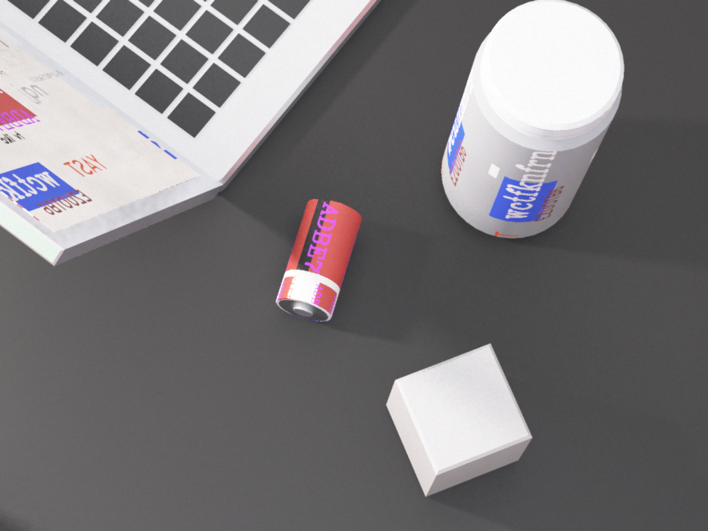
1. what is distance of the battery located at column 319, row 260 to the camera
~1080 millimetres
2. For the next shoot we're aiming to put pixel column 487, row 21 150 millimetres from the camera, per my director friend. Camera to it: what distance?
~1151 millimetres
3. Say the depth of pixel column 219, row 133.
~1110 millimetres
